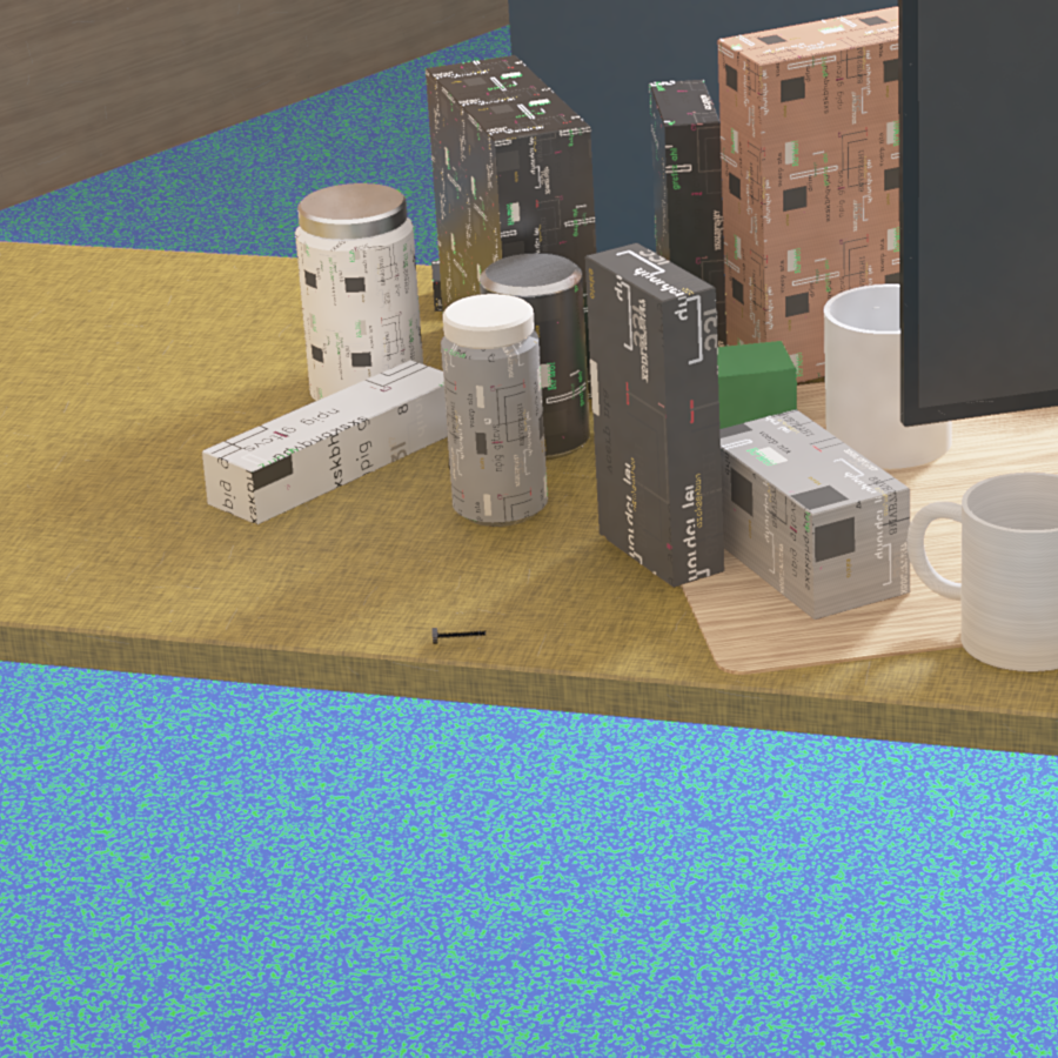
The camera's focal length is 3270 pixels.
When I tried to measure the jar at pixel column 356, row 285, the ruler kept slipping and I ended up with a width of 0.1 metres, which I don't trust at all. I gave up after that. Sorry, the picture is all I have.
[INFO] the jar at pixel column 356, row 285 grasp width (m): 0.08
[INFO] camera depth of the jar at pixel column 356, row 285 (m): 2.17
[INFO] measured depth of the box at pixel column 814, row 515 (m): 1.89
